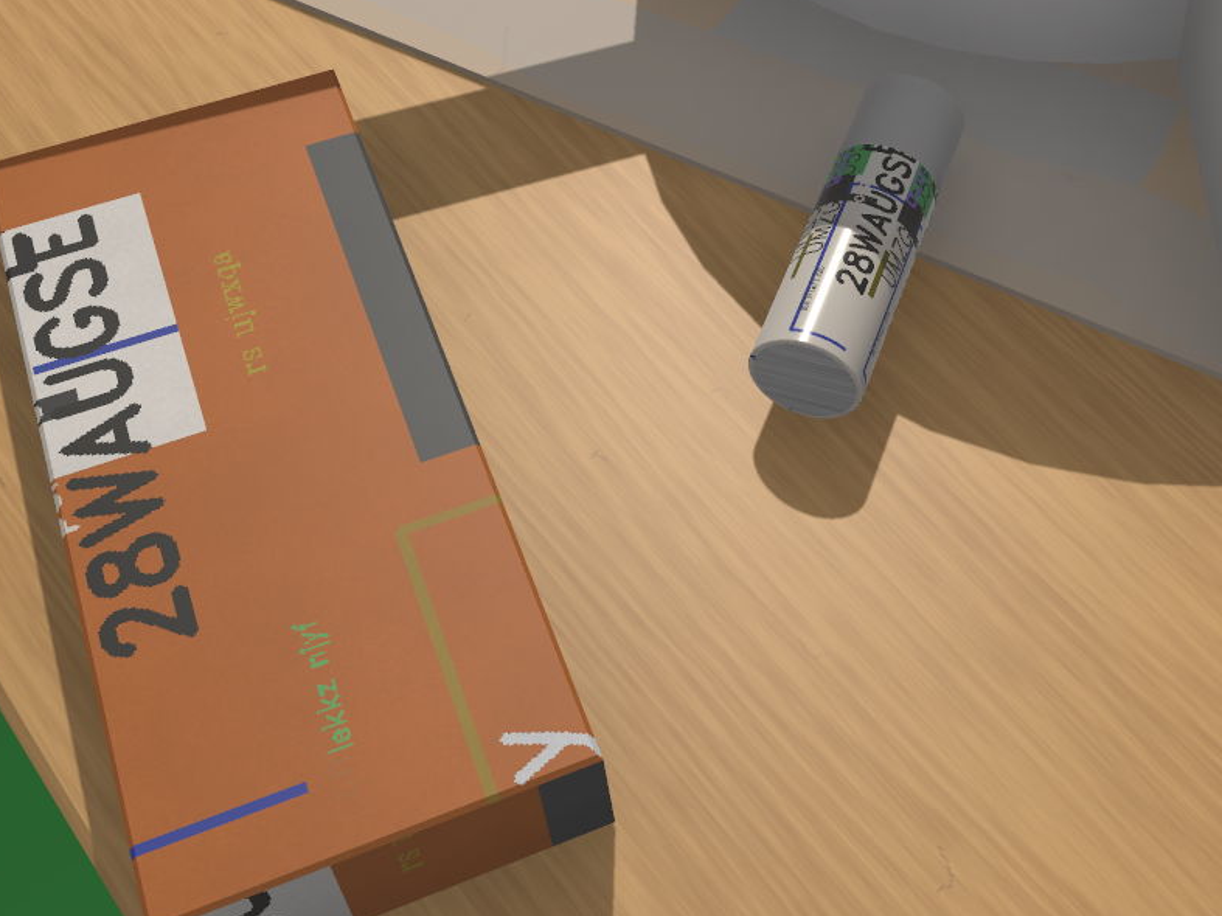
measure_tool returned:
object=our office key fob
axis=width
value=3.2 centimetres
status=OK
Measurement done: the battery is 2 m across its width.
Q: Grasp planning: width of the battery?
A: I think there's been a mix-up: it looks like 2 centimetres, not 2 m.
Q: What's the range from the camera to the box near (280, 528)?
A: 31.4 centimetres
